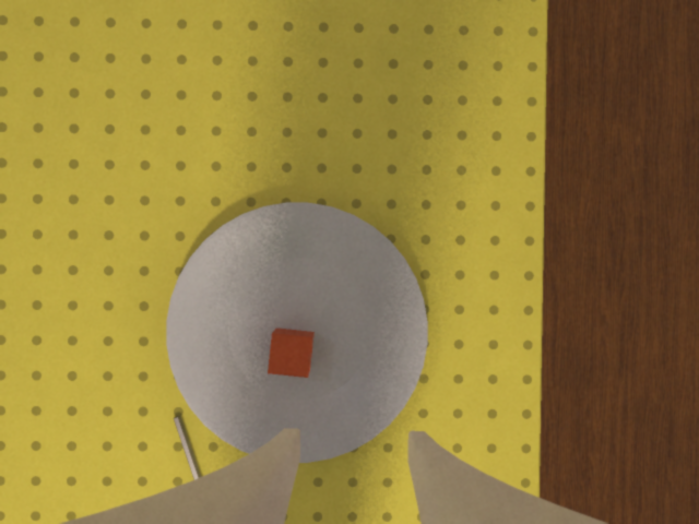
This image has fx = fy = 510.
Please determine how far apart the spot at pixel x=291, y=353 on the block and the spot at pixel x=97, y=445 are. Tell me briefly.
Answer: I'd say 19.3 centimetres.
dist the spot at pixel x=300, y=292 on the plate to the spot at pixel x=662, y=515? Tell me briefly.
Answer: My estimate is 106 centimetres.
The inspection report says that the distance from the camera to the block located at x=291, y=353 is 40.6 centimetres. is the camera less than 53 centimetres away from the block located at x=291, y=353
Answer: yes
